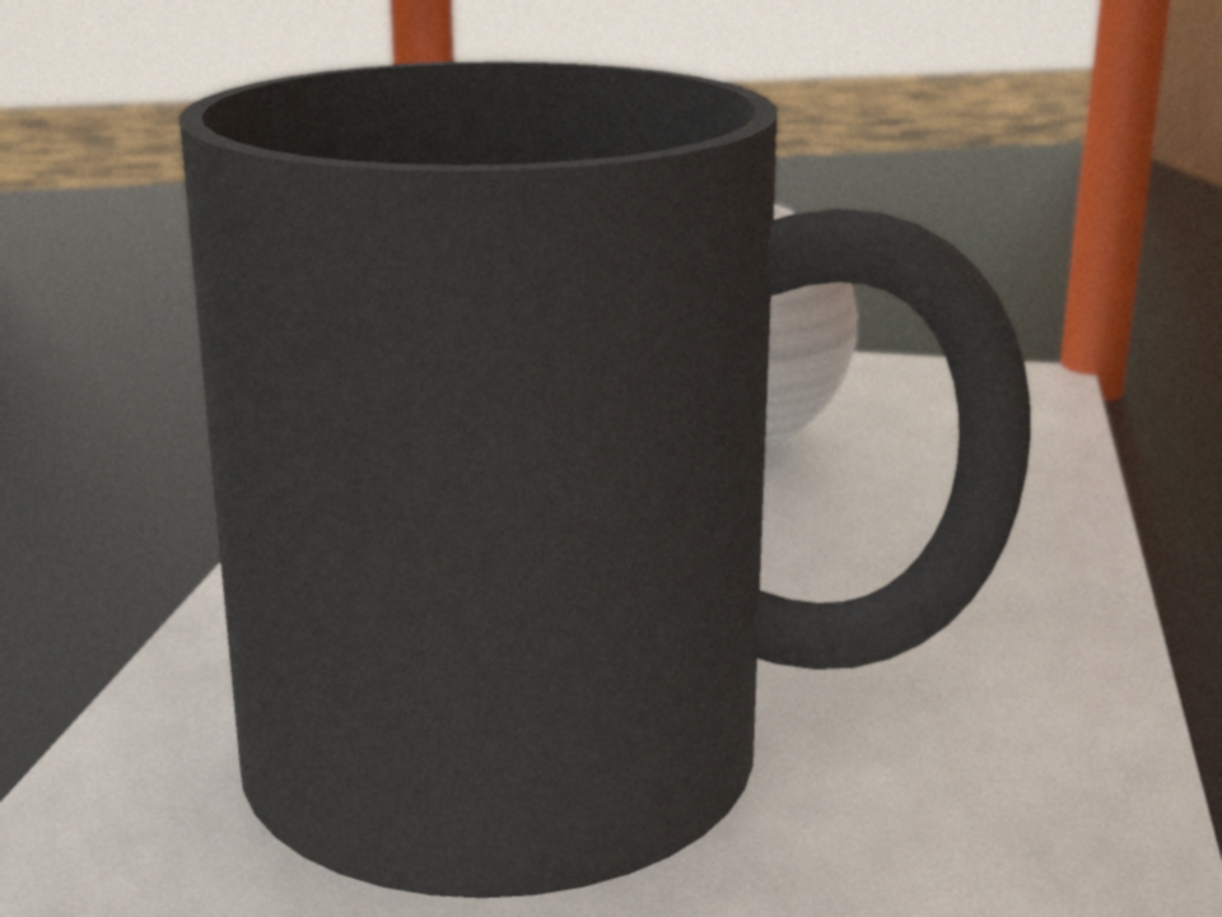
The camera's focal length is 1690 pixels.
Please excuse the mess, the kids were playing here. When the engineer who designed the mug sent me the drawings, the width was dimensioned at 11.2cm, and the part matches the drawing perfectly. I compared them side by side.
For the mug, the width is 11.2cm.
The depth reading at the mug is 20.8cm.
